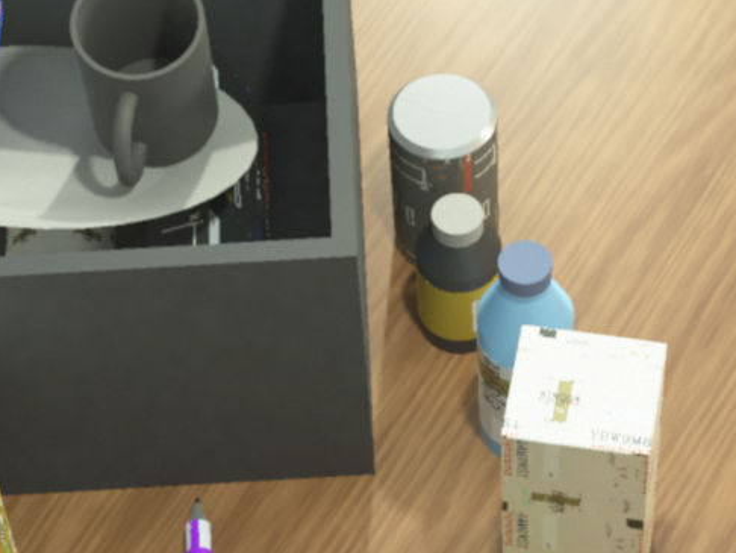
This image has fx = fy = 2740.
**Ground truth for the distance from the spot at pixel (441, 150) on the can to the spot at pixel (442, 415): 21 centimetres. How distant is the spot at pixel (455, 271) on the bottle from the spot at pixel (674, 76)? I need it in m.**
0.35 m

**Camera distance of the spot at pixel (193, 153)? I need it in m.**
2.09 m

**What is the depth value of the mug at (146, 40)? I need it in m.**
2.1 m

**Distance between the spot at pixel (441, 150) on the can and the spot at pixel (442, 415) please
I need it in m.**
0.21 m

